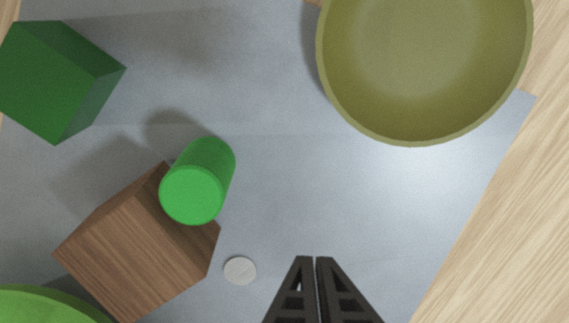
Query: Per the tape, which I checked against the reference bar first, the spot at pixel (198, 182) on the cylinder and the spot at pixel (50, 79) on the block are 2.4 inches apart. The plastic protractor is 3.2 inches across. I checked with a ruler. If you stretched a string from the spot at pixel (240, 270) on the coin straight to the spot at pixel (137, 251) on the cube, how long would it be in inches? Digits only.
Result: 2.4
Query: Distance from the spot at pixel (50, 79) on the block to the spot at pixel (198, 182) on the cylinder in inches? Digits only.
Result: 2.4
